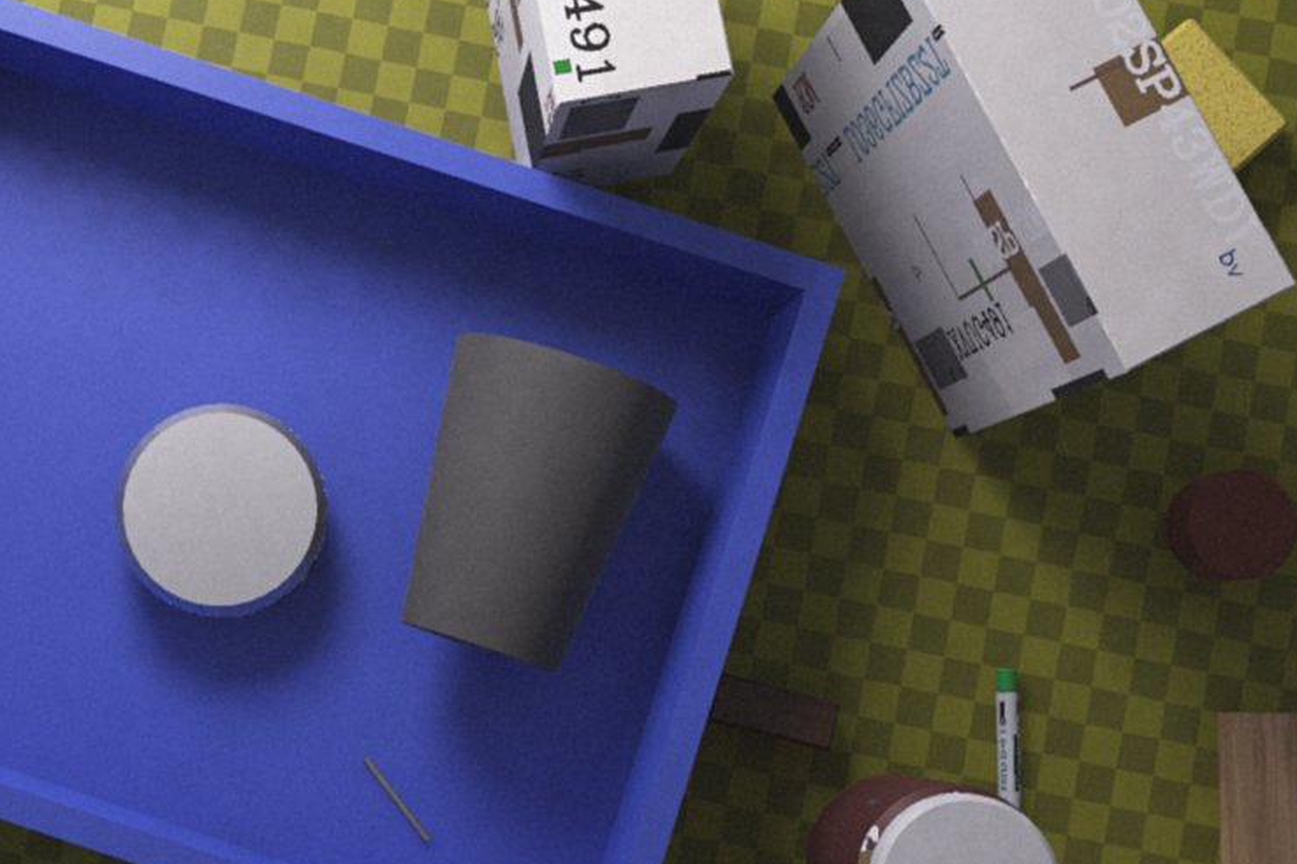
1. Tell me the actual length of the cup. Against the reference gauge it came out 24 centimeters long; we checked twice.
24 centimeters
